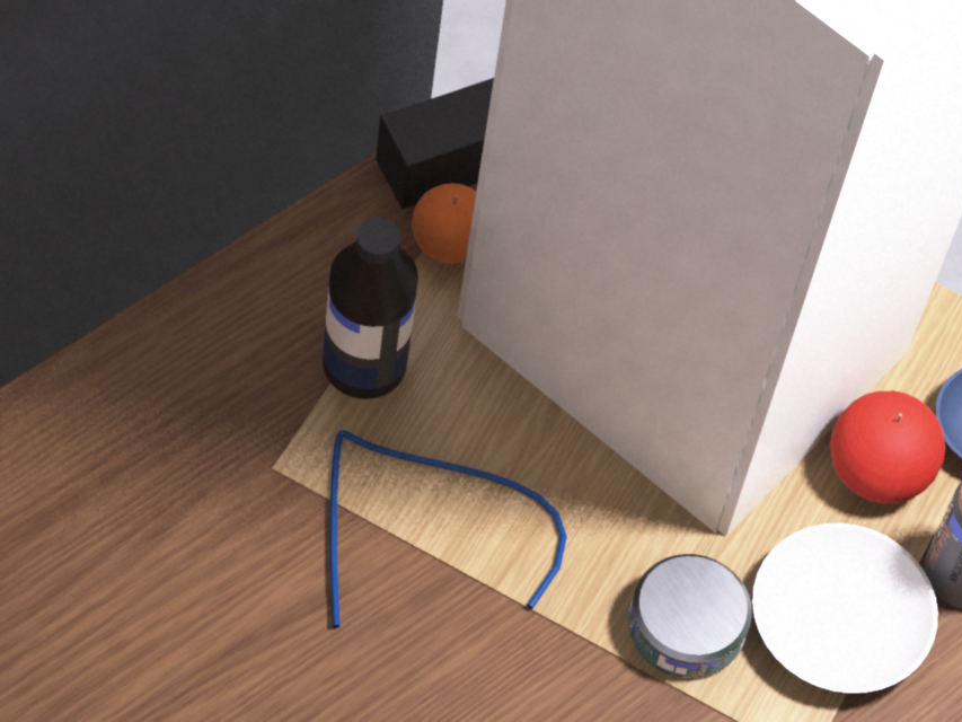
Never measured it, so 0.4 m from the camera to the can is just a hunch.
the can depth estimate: 2.3 m
